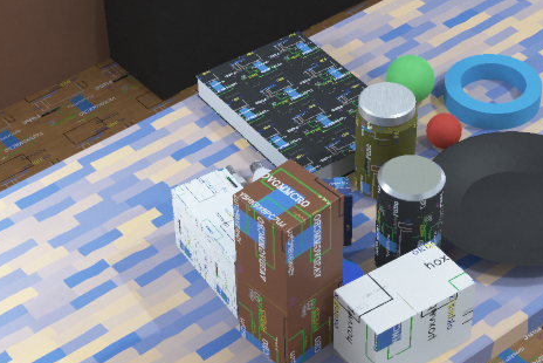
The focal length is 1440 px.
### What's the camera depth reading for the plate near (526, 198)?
Depth: 5.1 ft.

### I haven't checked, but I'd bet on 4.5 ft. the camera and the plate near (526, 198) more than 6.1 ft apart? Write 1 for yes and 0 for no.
0

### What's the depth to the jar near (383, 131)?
Roughly 4.9 ft.

